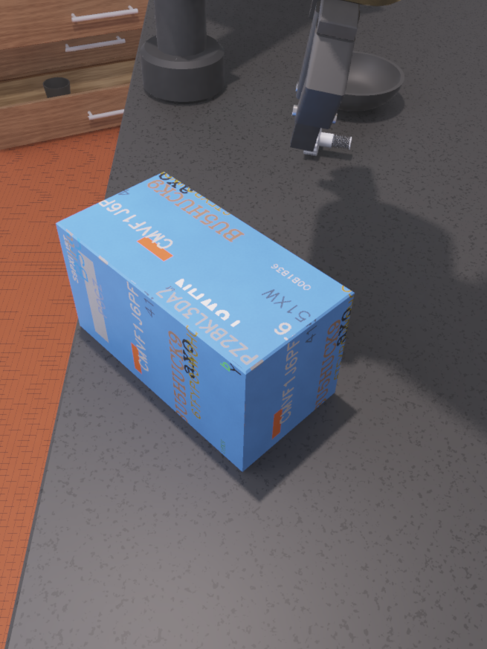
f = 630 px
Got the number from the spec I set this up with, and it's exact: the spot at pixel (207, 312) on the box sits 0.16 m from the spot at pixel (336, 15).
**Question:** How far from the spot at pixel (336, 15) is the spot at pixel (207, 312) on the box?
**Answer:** 0.16 m

